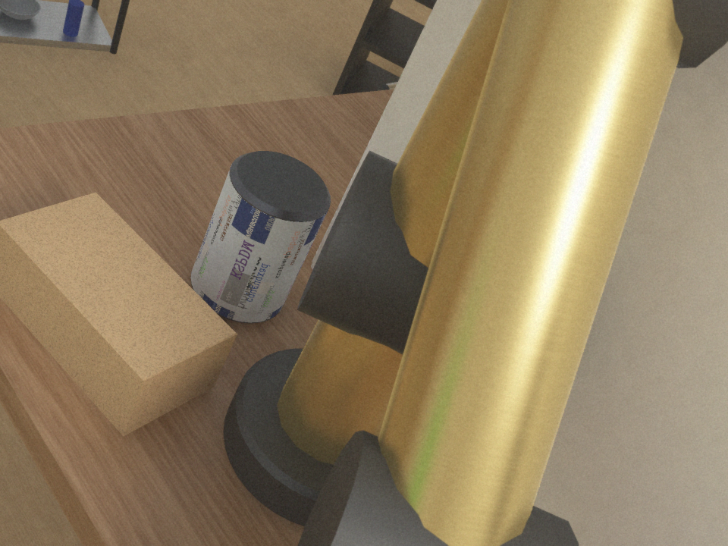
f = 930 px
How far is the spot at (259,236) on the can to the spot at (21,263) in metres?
0.154 m.
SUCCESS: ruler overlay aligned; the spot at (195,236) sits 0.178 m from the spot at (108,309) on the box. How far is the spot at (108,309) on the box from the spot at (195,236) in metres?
0.178 m.
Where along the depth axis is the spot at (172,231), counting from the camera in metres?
0.729 m.
